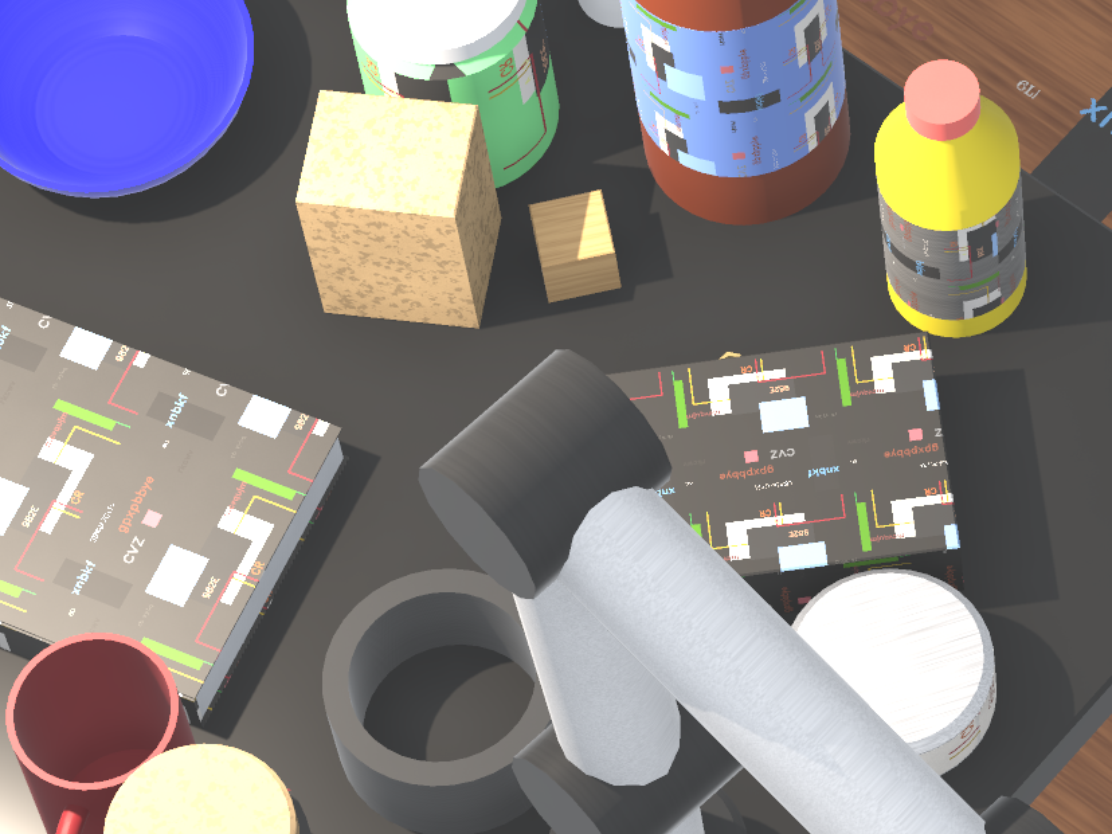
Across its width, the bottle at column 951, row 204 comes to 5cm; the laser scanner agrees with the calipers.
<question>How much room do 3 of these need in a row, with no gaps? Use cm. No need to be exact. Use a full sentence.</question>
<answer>Going by the figure you gave, it's 15cm.</answer>
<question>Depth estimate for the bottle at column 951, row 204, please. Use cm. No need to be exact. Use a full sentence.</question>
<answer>The bottle at column 951, row 204 is at a depth of 223cm.</answer>
